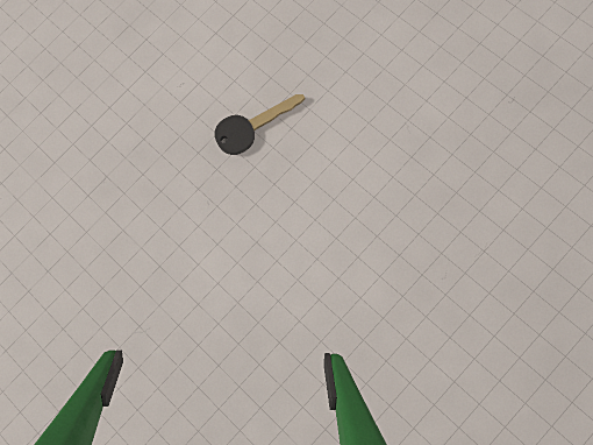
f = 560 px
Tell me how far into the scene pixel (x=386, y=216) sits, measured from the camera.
Around 289 millimetres
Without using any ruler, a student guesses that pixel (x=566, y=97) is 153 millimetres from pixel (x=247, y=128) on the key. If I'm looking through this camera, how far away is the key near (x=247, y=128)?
Around 301 millimetres
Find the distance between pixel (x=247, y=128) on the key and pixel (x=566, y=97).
Around 166 millimetres
